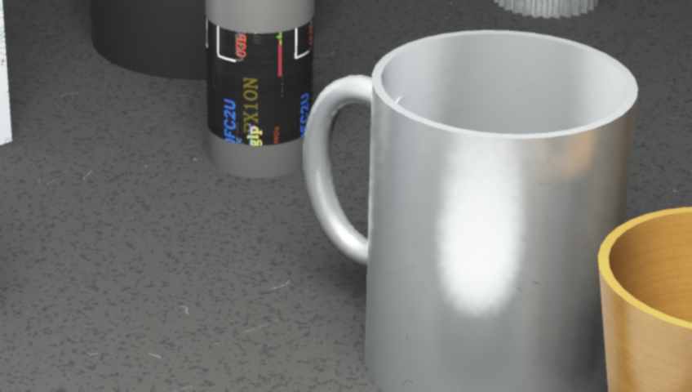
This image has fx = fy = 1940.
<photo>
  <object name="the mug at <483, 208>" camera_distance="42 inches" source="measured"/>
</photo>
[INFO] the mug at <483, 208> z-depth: 42 inches.
